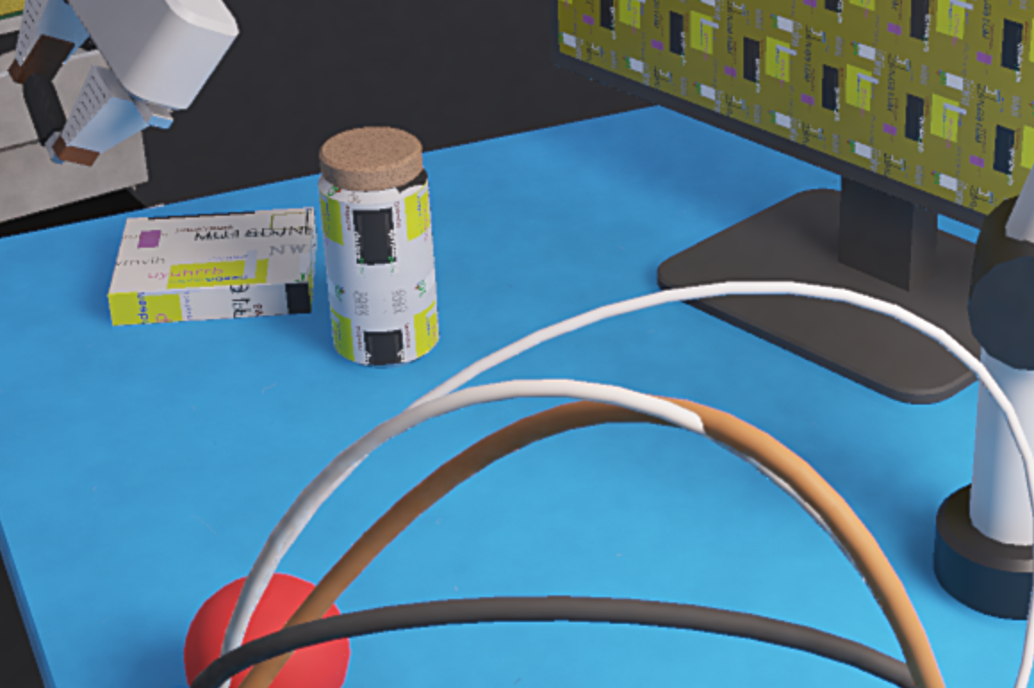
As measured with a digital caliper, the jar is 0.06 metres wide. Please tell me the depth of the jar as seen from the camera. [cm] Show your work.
Actual size ≈ 6.0 cm (your figure)
Edge pixels: (324, 253), (432, 242)
Size in the image = √((432 − 324)² + (253 − 242)²) = 109 px
Focal length ≈ 2070 px
Distance from the camera = focal length × actual size ÷ size in the image = 2070 × 6.0 ÷ 109 = 113.9 cm
